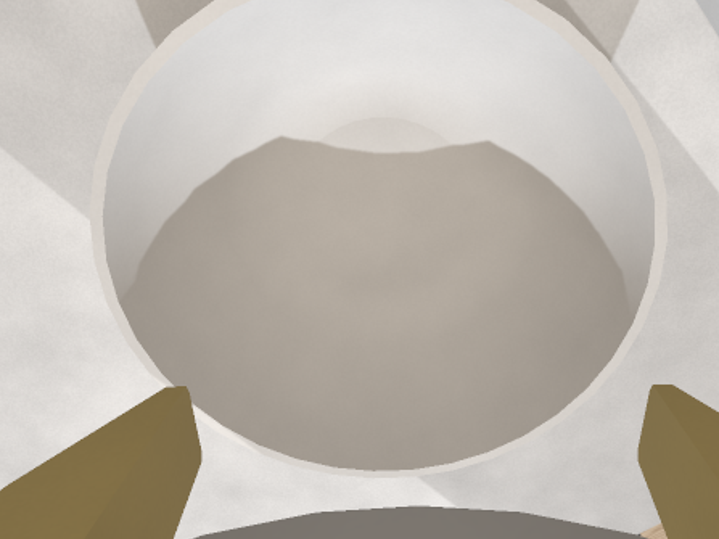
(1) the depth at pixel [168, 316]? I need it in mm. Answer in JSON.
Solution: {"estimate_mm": 179}
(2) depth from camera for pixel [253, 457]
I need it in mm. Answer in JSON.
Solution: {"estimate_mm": 249}
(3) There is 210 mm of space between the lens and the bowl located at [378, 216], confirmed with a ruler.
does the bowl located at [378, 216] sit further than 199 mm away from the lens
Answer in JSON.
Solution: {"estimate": true}
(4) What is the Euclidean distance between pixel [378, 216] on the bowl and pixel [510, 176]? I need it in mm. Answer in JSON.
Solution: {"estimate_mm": 45}
